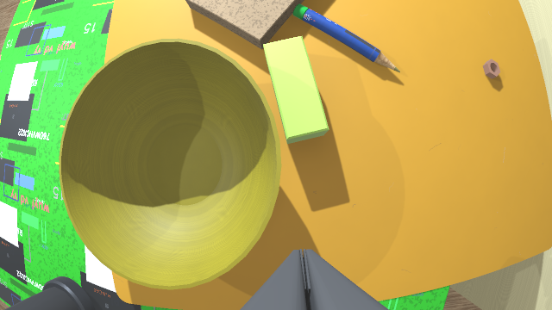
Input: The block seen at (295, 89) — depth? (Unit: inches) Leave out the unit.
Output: 8.8
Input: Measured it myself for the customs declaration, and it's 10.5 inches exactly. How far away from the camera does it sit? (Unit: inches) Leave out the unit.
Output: 10.5
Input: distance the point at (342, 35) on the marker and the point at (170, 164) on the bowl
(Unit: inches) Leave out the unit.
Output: 9.9
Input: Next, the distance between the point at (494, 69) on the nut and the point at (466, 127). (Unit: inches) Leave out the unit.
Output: 4.3
